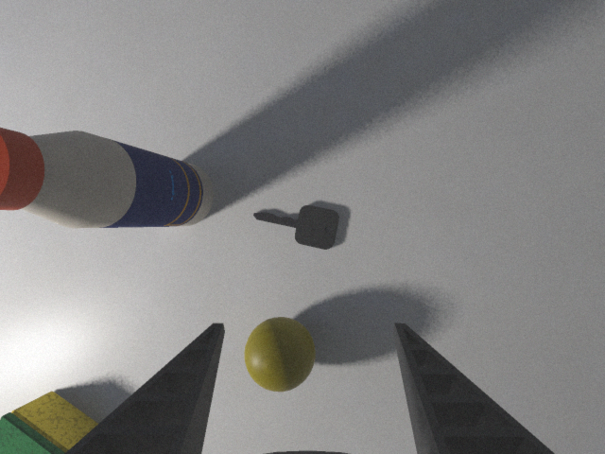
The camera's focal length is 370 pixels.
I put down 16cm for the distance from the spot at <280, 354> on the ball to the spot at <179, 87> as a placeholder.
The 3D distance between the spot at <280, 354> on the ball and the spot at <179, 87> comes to 19.3cm.
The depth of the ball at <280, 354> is 20.1cm.
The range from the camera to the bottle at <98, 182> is 15.5cm.
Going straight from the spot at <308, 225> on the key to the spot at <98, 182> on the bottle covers 12.2cm.
